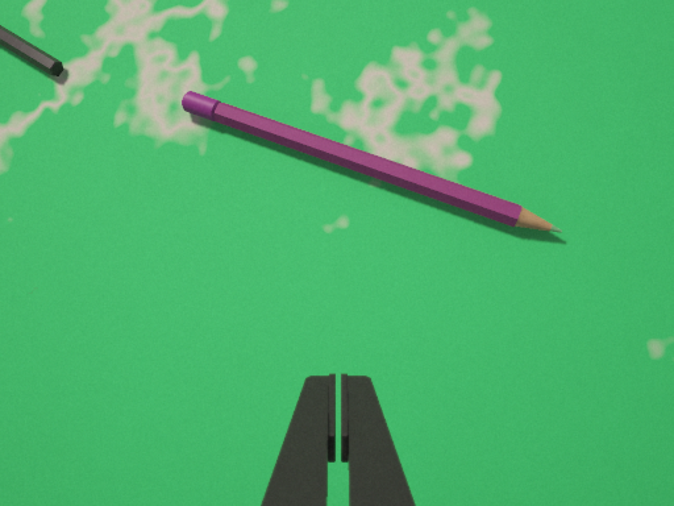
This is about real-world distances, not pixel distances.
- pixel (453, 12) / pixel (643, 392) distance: 131 millimetres
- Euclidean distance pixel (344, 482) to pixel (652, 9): 175 millimetres
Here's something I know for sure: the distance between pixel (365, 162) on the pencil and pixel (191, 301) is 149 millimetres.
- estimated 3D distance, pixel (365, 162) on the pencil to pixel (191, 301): 149 millimetres
